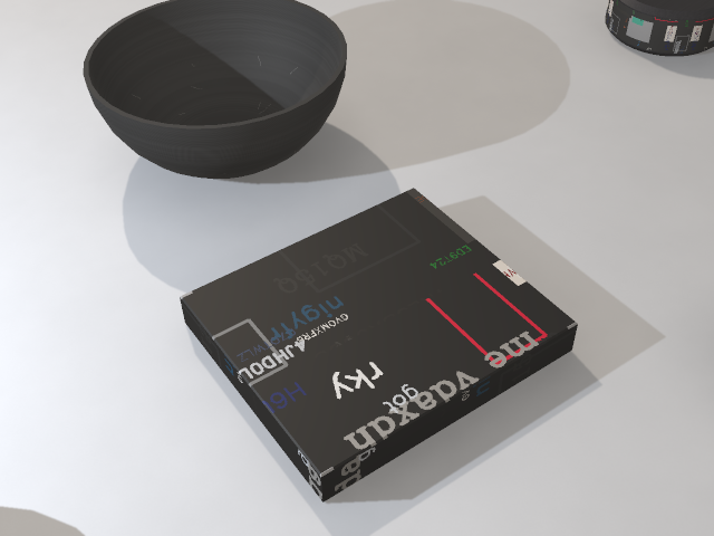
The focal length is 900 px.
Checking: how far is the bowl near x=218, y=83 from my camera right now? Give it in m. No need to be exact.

approx. 0.6 m

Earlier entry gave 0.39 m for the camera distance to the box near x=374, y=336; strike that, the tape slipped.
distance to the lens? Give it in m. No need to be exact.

approx. 0.42 m

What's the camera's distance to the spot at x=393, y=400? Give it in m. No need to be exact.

approx. 0.4 m

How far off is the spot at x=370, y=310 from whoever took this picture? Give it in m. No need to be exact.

approx. 0.44 m

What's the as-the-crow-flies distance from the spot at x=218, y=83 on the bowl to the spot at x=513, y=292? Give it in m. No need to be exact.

approx. 0.27 m

